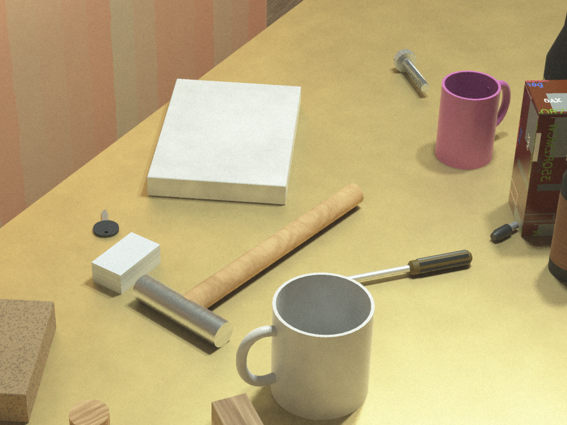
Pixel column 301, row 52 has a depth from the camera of 1.81 m.
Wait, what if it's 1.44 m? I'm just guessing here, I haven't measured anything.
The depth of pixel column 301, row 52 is 1.81 m.
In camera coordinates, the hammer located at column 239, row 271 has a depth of 1.39 m.
